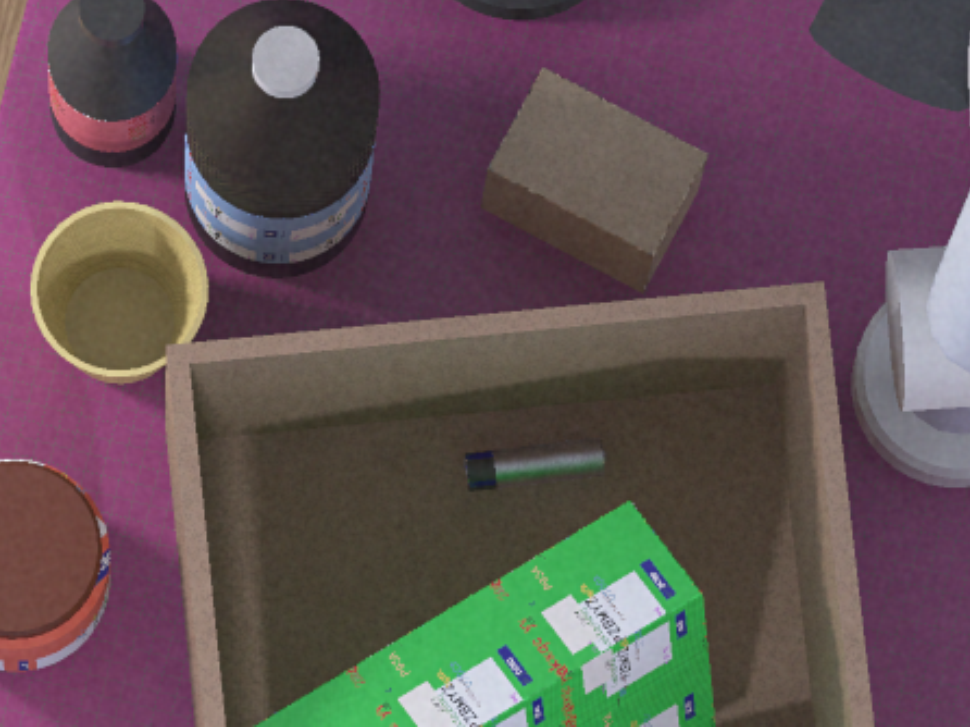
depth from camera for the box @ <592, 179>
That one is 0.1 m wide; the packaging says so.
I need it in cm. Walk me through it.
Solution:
True size ≈ 10.0 cm (given)
Endpoints: (508, 135), (679, 225)
Size in pixels = √((679 - 508)² + (225 - 135)²) = 193 px
Focal length ≈ 10190 px
Distance from the camera = focal length × true size / size in pixels = 10190 × 10.0 / 193 = 528.0 cm
